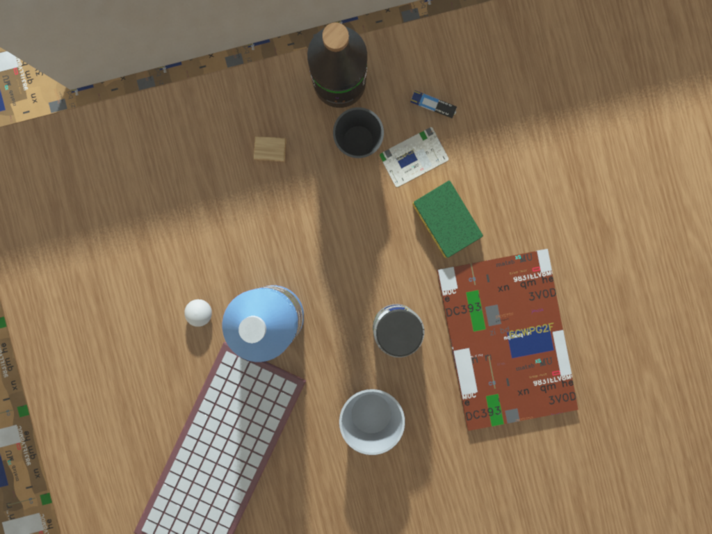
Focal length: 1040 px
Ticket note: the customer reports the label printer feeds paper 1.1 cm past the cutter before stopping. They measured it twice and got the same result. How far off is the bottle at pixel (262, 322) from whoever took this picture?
118.4 cm

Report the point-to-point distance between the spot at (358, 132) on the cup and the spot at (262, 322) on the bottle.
41.4 cm

